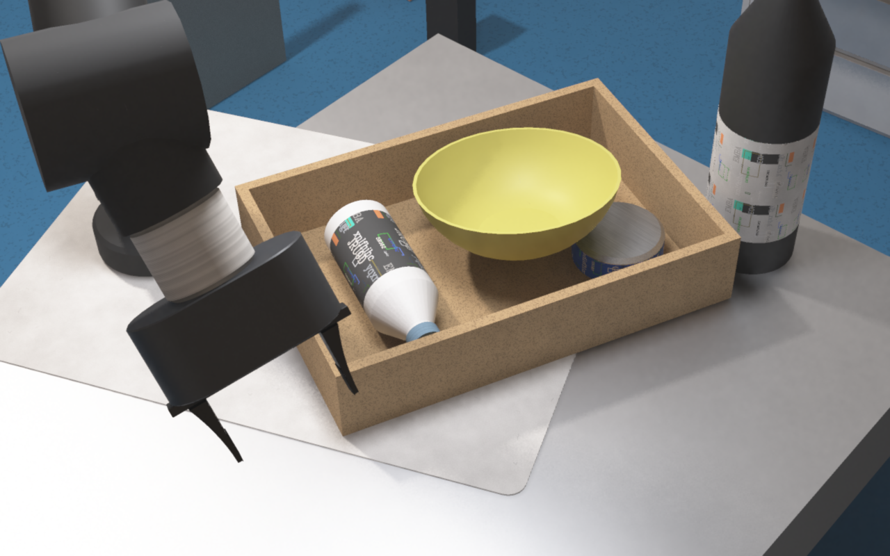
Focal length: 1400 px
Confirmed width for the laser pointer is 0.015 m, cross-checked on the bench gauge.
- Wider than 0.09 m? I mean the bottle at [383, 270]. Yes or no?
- no
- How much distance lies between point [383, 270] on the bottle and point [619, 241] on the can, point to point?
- Roughly 0.22 m in a straight line.
